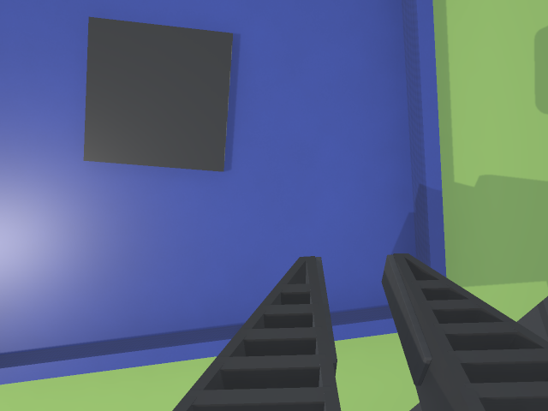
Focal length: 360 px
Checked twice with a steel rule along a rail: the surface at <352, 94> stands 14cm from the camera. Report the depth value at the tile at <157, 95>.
13.1cm.
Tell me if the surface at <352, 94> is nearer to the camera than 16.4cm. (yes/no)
Yes.
